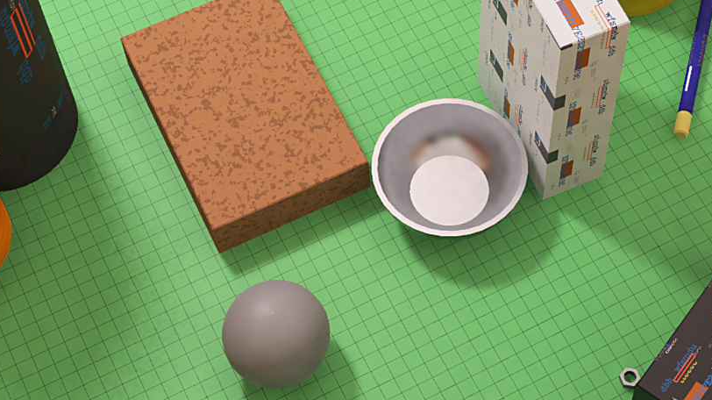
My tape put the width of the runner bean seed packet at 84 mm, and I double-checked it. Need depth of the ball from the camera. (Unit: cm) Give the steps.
Physical size ≈ 5.5 cm
Edge pixels: (237, 372), (314, 295)
Size in pixels = sqrt((314 - 237)^2 + (372 - 295)^2) = 109 px
Focal length ≈ 1640 px
Distance = focal length * physical size / size in pixels = 1640 * 5.5 / 109 = 82.8 cm
